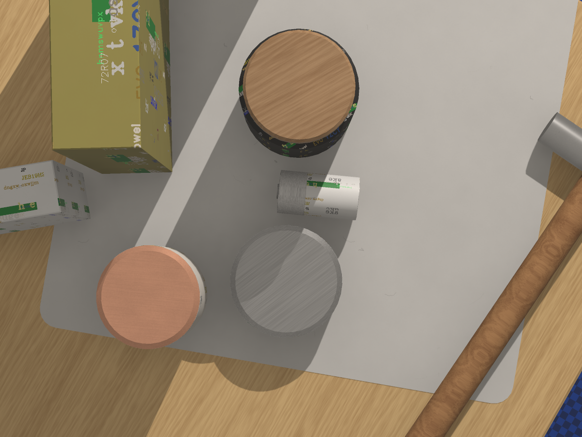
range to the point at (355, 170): 51.4 inches
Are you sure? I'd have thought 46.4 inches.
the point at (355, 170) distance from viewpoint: 51.4 inches
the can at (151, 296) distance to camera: 46.9 inches
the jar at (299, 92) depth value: 46.5 inches
